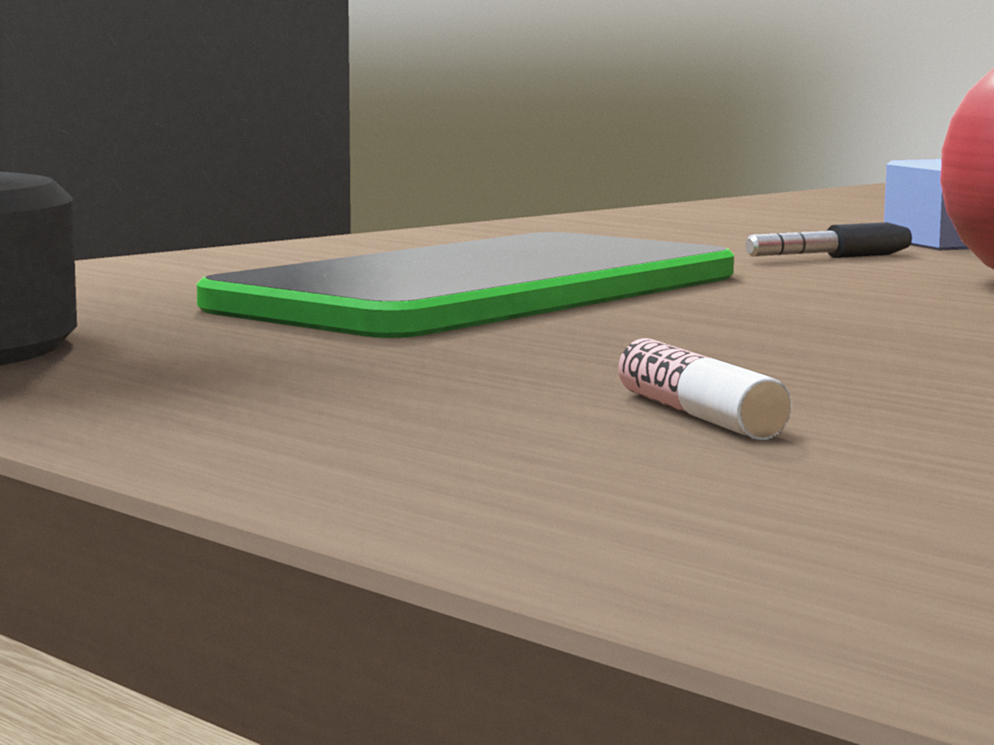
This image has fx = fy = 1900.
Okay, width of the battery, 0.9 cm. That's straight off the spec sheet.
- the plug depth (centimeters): 49.8
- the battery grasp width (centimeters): 0.9
